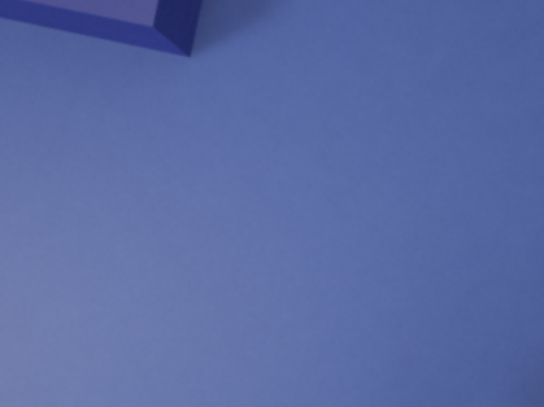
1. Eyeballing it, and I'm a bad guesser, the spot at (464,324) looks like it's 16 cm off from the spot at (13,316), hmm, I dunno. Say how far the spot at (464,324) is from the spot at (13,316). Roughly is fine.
Going straight from the spot at (464,324) to the spot at (13,316) covers 14 cm.
